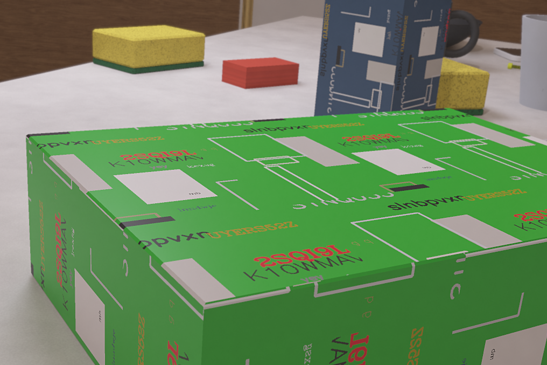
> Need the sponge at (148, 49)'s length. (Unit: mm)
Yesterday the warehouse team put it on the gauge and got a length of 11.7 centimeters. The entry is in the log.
117mm
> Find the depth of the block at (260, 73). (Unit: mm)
approx. 782mm
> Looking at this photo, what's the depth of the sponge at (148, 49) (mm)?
approx. 799mm
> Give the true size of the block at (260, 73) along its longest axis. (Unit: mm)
approx. 79mm
